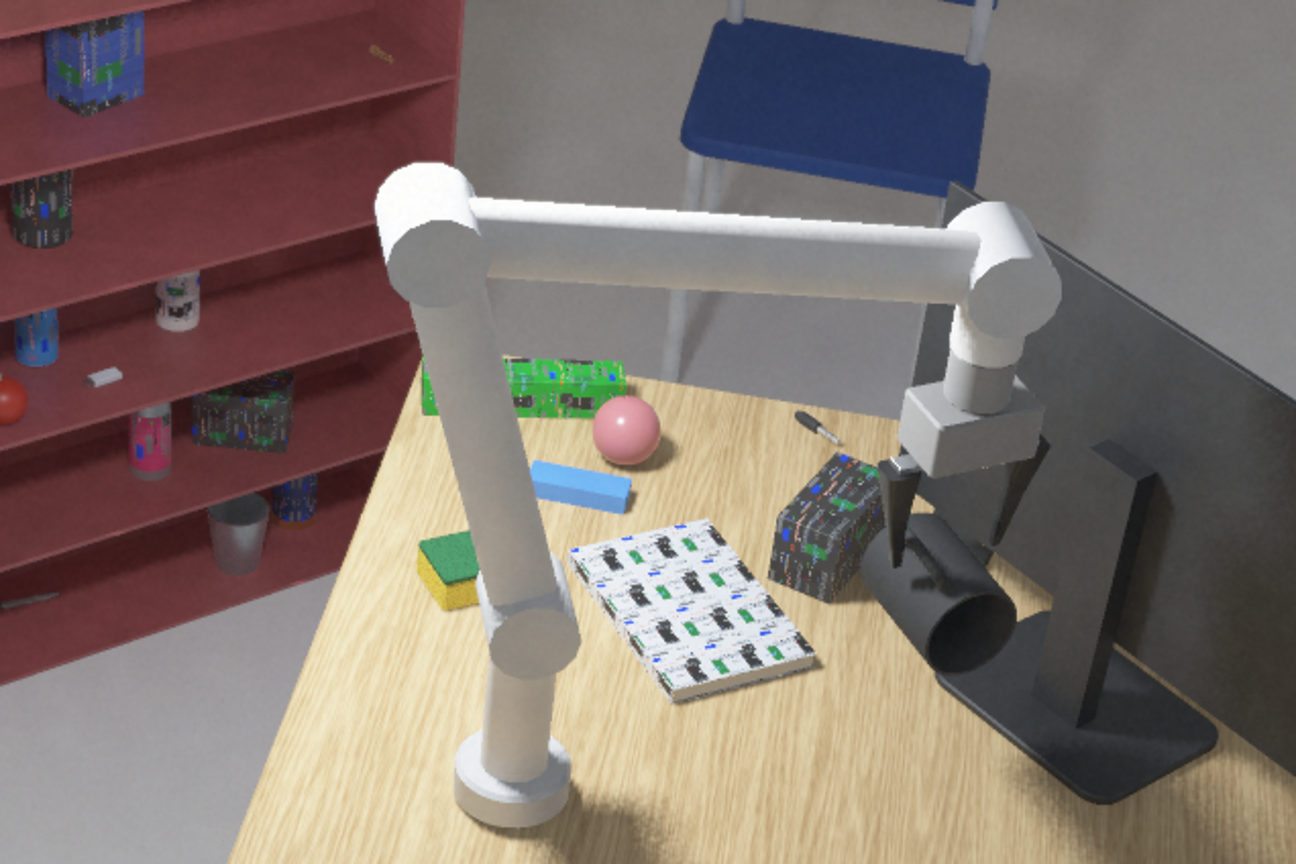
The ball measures 0.06 m across.
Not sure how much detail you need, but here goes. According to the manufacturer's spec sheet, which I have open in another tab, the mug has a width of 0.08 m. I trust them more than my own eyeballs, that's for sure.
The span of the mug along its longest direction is 0.11 m.
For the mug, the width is 0.08 m.
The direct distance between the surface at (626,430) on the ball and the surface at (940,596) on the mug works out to 0.52 m.
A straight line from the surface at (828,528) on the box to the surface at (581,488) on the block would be 0.25 m long.
